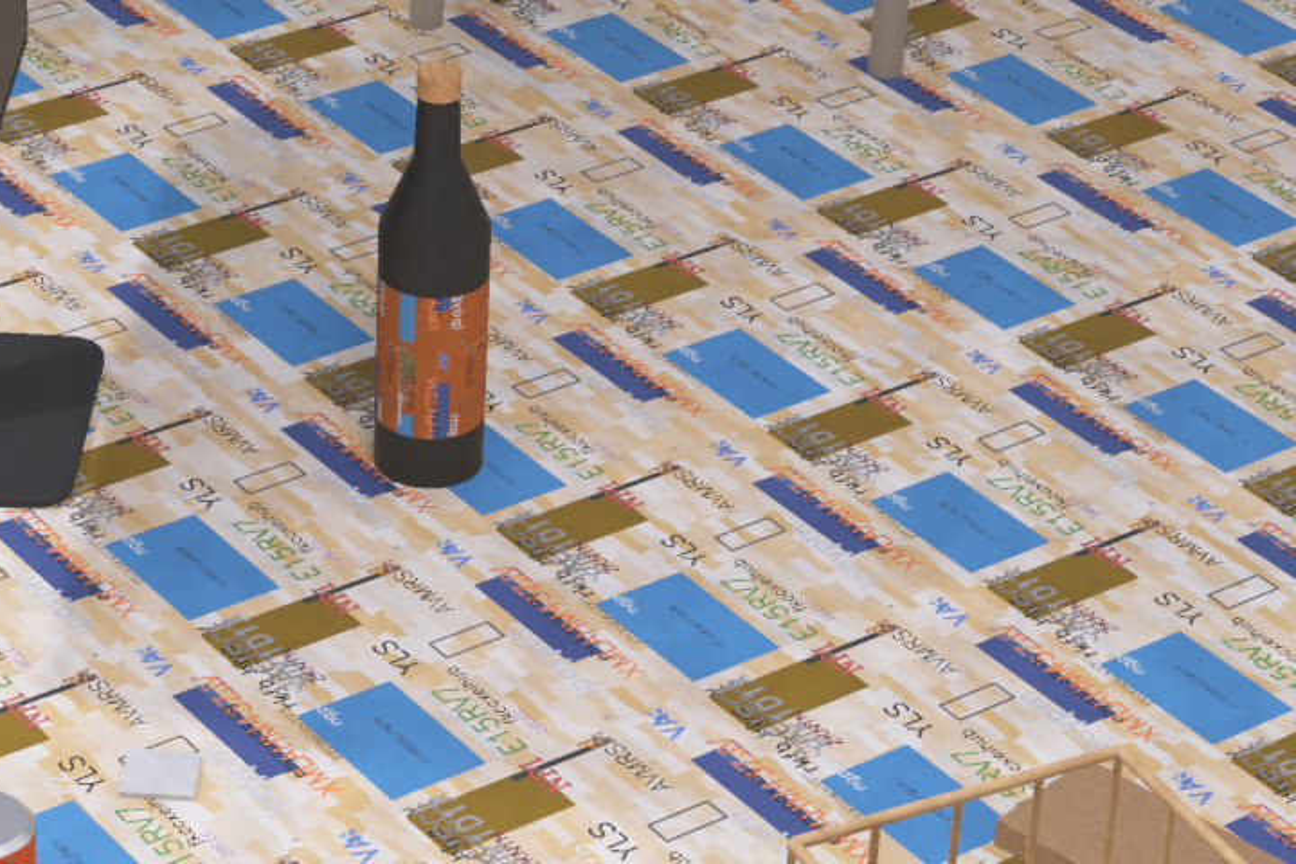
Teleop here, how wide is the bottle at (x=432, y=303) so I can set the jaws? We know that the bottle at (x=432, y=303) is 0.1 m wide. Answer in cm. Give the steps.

Real span ~ 10.0 cm, as given
No estimate is needed, so the answer is 10.0 cm.
